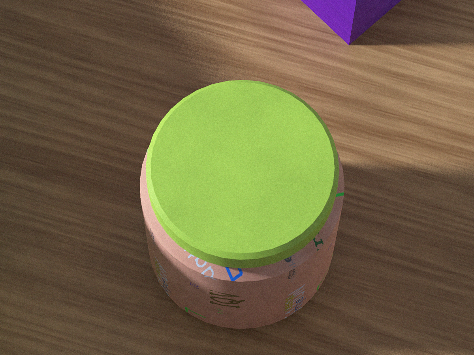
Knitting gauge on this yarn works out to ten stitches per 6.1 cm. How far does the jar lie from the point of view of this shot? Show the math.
Actual size ≈ 8.2 cm
Edges: (142, 210), (343, 198)
Size in the image = √((343 − 142)² + (210 − 198)²) = 201 px
Focal length ≈ 1550 px
Distance = focal length × actual size ÷ size in the image = 1550 × 8.2 ÷ 201 = 63.2 cm
